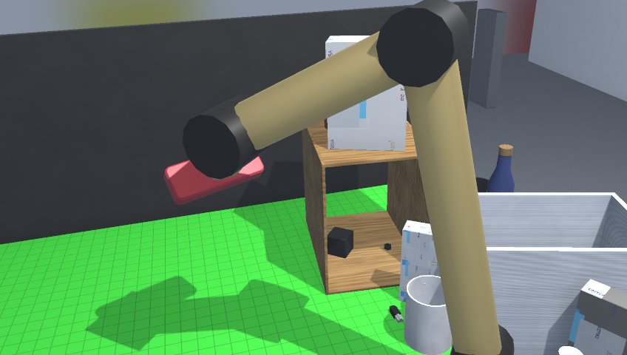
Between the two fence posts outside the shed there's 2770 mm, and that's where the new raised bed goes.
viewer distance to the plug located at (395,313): 979 mm
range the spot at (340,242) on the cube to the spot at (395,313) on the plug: 232 mm
